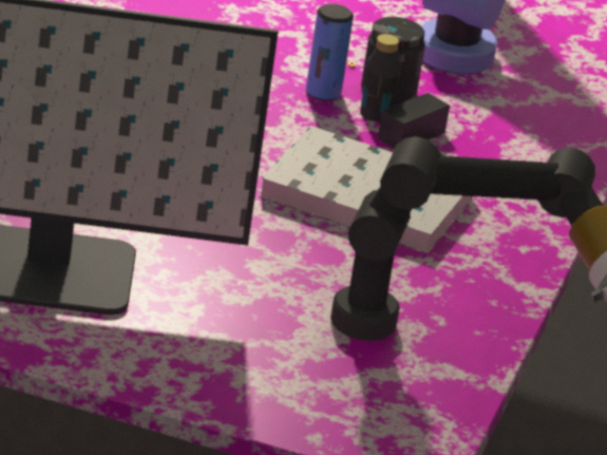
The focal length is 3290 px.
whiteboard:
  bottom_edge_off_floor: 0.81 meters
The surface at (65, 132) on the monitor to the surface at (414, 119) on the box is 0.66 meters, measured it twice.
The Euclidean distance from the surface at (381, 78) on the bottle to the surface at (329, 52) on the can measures 0.09 meters.
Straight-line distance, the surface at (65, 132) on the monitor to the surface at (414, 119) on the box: 0.66 meters.
